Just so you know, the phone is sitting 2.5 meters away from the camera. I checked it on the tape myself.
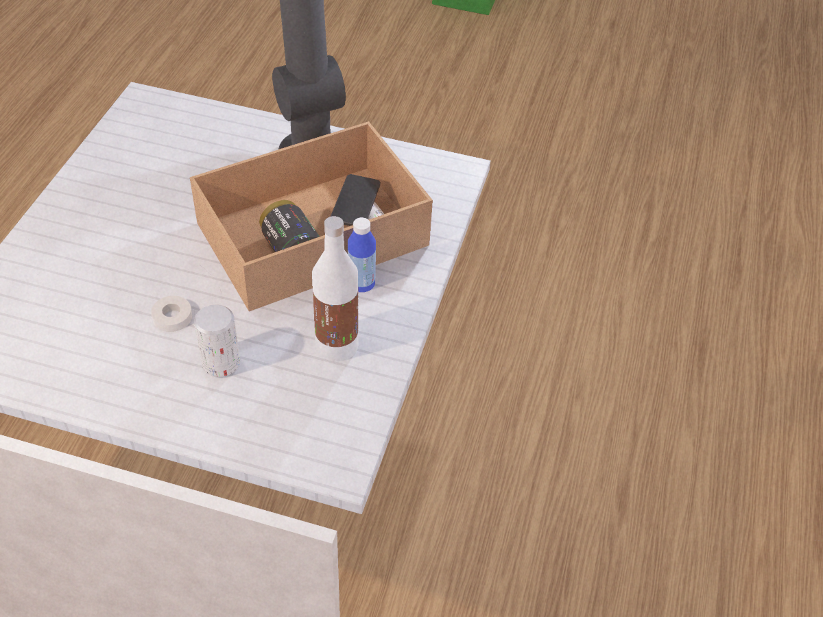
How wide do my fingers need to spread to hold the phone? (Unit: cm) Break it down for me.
Depth ≈ 250.0 cm (from the question)
Endpoints: (339, 194), (372, 206)
Size in the image = √((372 − 339)² + (206 − 194)²) = 35 px
Focal length ≈ 1010 px
Physical size = depth × size in the image / focal length = 250.0 × 35 / 1010 = 8.7 cm
